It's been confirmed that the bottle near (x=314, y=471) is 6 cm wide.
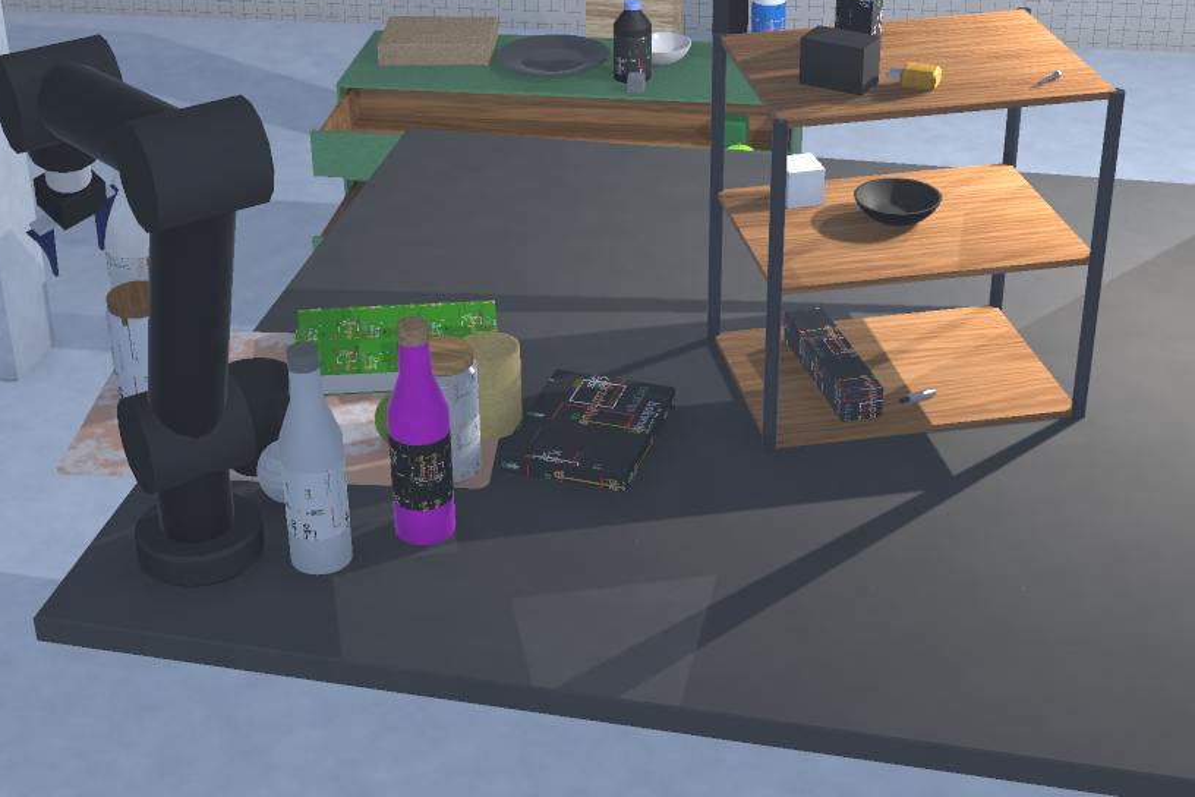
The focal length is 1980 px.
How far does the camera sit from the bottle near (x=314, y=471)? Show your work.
True size = 6.0 cm (given)
Edge pixels: (282, 461), (343, 454)
Size in the image = √((343 - 282)² + (461 - 454)²) = 61 px
Depth = focal length · true size / size in the image = 1980 · 6.0 / 61 = 194.8 cm
